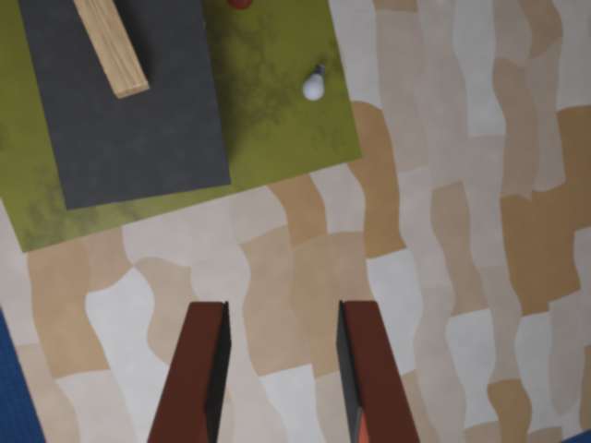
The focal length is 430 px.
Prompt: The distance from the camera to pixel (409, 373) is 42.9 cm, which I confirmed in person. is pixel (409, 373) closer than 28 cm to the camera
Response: no

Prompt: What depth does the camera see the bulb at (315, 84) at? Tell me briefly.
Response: 34.7 cm.

